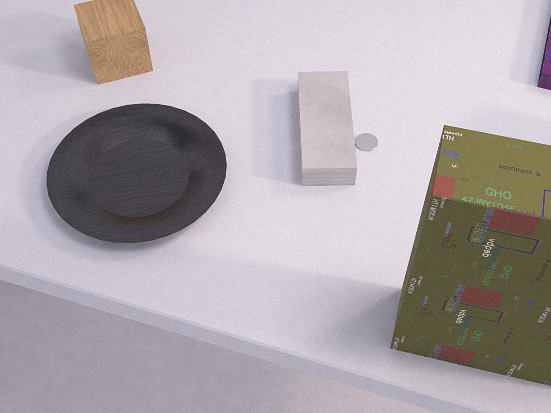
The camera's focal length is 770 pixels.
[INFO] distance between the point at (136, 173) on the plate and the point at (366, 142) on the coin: 22.5 centimeters
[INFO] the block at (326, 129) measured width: 5.2 centimeters
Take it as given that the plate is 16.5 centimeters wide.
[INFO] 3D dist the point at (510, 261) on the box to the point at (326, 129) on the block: 28.6 centimeters
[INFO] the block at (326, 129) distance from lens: 73.7 centimeters
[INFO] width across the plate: 16.5 centimeters
